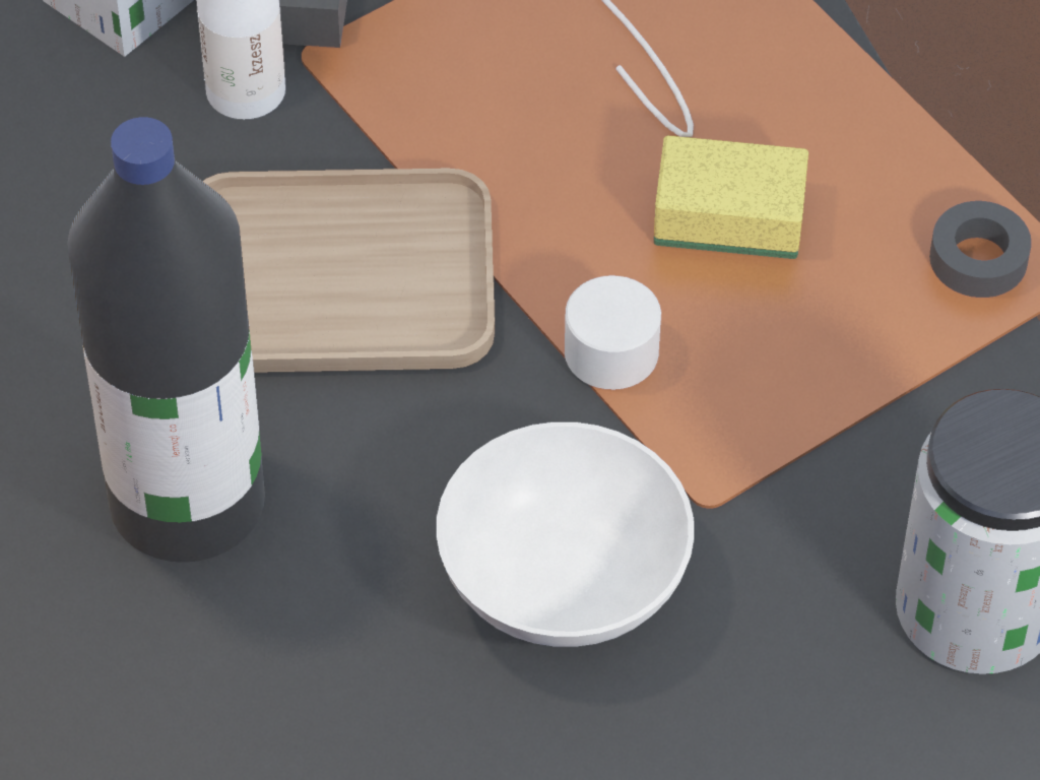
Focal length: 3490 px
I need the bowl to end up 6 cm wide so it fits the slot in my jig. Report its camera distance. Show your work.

True size ≈ 13.9 cm
Edges: (437, 534), (693, 534)
Size in the image = 693 - 437 = 256 px
Distance = focal length · true size / size in the image = 3490 · 13.9 / 256 = 189.5 cm
